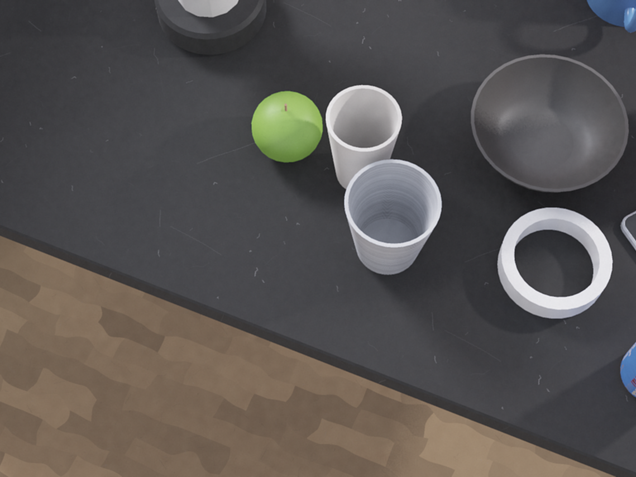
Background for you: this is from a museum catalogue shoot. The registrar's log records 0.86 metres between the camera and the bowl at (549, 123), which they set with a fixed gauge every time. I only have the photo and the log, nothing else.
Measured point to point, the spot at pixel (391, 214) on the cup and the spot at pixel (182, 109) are 0.19 metres apart.
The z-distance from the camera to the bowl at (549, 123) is 0.86 metres.
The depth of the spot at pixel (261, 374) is 1.44 metres.
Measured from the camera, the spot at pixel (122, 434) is 1.41 metres away.
